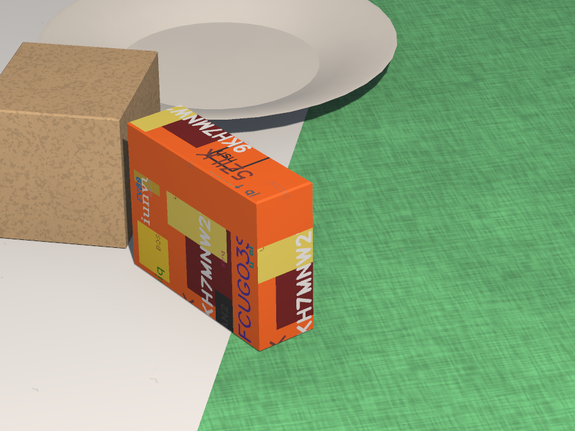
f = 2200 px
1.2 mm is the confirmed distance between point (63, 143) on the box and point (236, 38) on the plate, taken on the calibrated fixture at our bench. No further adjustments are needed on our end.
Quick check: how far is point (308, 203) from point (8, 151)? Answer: about 155 mm
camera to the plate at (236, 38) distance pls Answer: about 1178 mm
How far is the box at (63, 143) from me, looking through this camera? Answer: about 969 mm
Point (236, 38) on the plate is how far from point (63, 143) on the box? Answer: 1.2 mm can't be right. It looks like about 229 mm.
